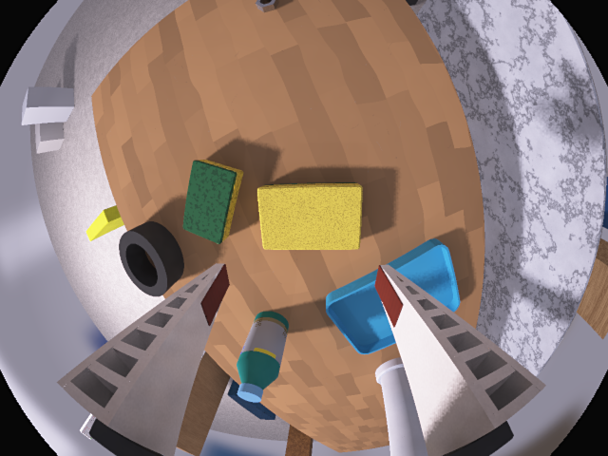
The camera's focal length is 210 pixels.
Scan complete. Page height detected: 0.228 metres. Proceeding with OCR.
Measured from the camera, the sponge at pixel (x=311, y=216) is 0.226 metres away.
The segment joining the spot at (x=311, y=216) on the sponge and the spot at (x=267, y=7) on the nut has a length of 0.284 metres.
